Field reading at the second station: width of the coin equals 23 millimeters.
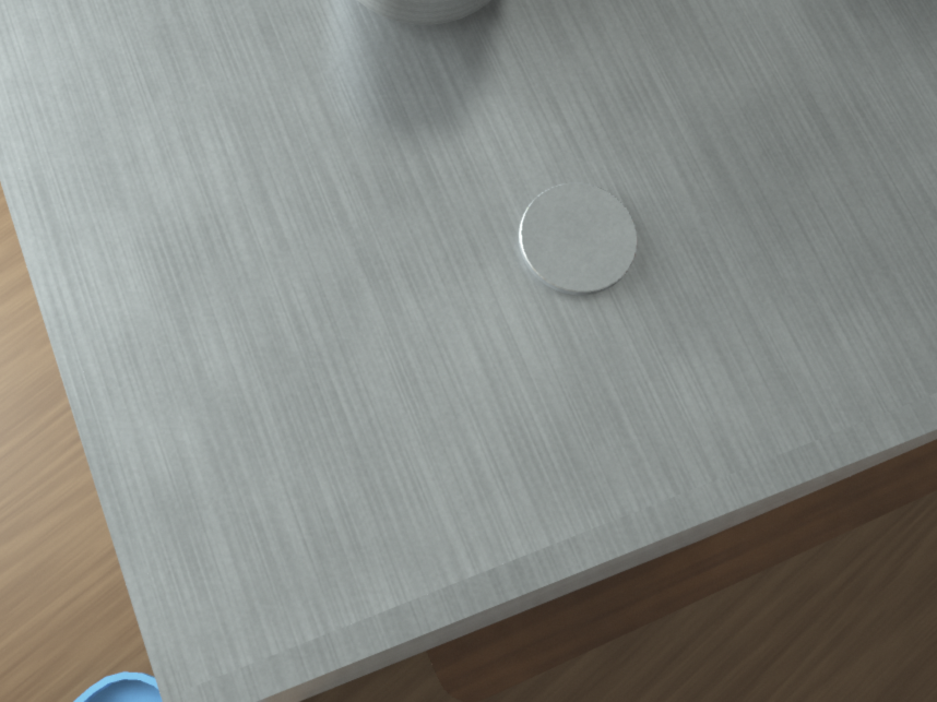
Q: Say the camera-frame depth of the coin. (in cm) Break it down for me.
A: True size ≈ 2.3 cm (from the question)
Opposite edges: (519, 239), (637, 239)
Apparent size = 637 - 519 = 118 px
Focal length ≈ 1160 px
Depth = focal length * true size / apparent size = 1160 * 2.3 / 118 = 22.6 cm
